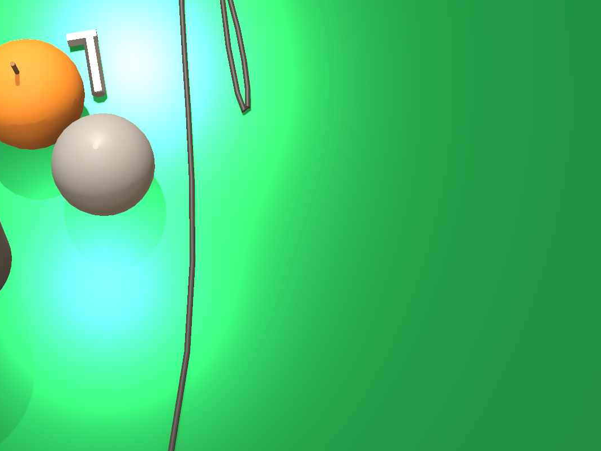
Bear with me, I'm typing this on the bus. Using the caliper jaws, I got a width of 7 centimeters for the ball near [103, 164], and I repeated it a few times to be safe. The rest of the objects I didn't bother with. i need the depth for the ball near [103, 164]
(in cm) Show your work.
Real span ≈ 7.0 cm (your figure)
Edges: (54, 180), (151, 148)
Span in the image = √((151 - 54)² + (180 - 148)²) = 102 px
Focal length ≈ 840 px
Distance = focal length · real span / span in the image = 840 · 7.0 / 102 = 57.6 cm
